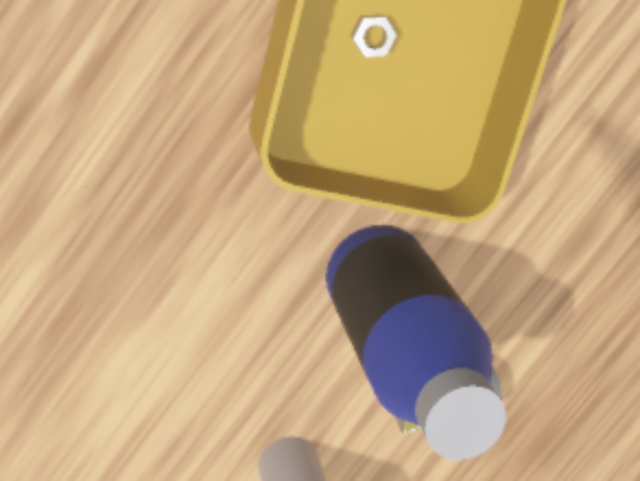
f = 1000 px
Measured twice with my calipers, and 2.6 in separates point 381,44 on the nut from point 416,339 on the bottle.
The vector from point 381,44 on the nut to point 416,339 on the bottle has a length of 2.6 in.
